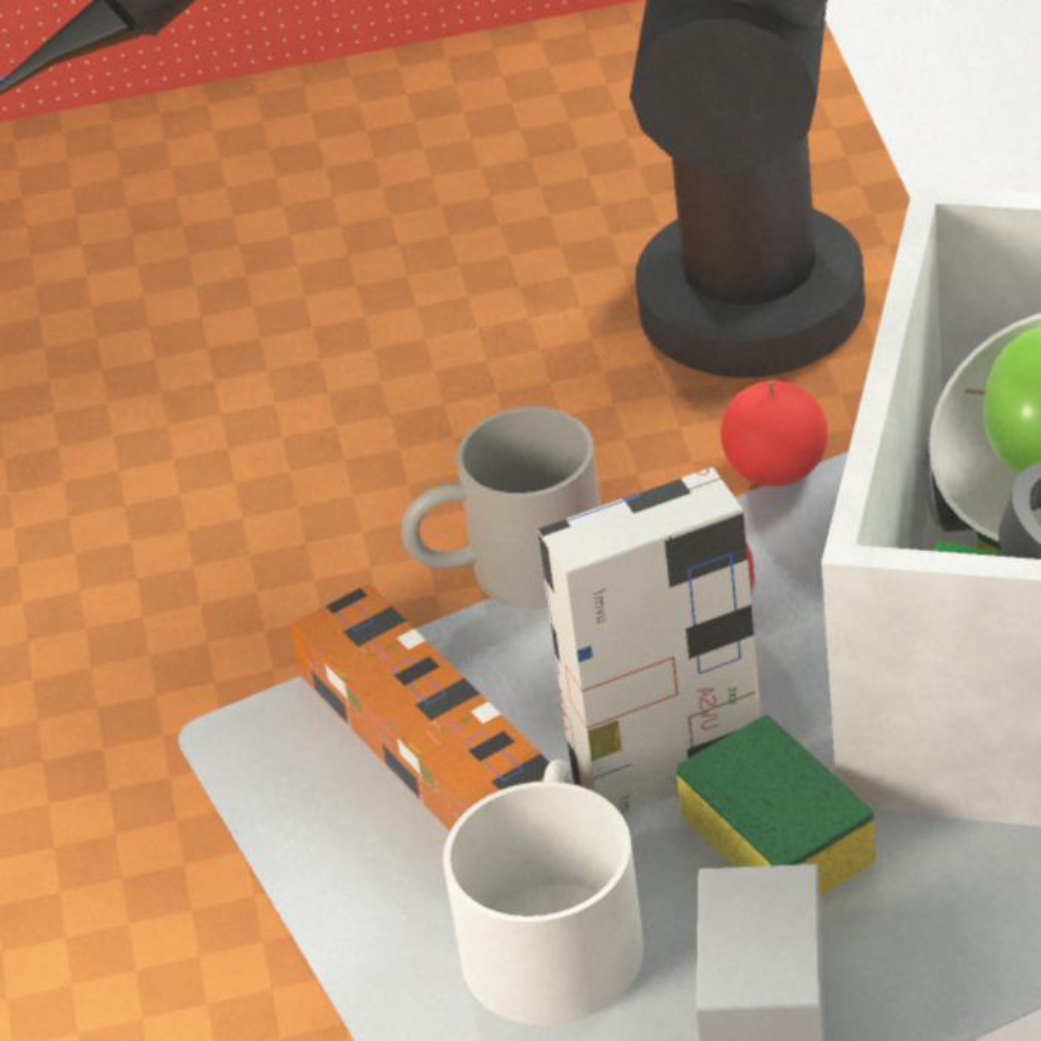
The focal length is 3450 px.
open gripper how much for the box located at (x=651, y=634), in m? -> 0.1 m.
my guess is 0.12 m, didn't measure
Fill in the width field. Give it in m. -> 0.1 m.
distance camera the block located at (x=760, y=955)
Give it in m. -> 1.6 m.
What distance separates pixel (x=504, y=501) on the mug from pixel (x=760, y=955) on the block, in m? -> 0.34 m.
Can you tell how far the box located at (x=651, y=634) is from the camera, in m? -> 1.69 m.
